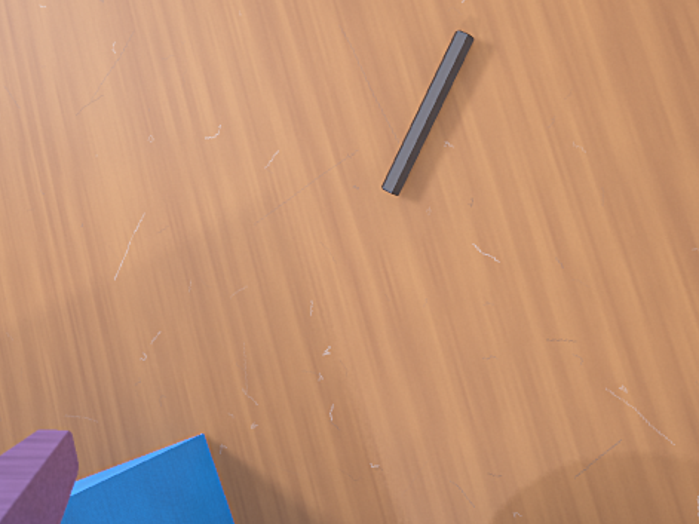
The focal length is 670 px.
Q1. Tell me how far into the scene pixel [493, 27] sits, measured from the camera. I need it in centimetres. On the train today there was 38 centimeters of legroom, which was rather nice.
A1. 19

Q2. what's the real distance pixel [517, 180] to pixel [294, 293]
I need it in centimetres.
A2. 8

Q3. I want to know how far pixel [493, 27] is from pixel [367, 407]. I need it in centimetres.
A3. 12

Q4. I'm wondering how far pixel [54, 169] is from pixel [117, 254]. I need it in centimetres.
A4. 4

